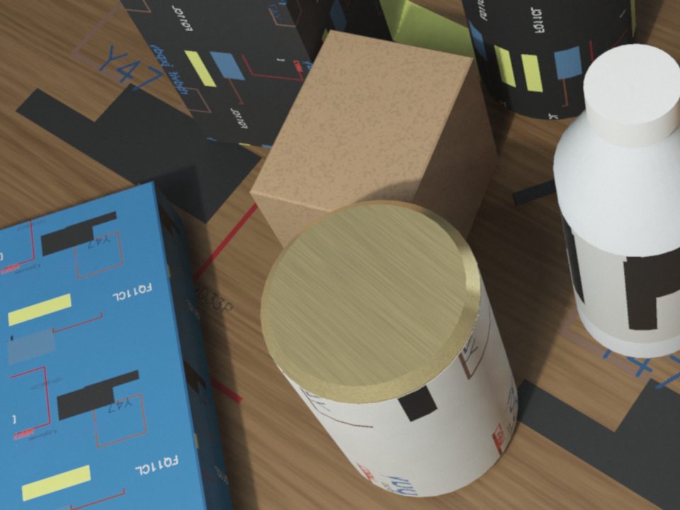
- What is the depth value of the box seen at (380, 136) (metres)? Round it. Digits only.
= 0.45
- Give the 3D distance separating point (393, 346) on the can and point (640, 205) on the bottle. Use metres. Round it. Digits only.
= 0.09
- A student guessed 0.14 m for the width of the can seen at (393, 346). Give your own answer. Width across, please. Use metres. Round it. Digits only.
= 0.07
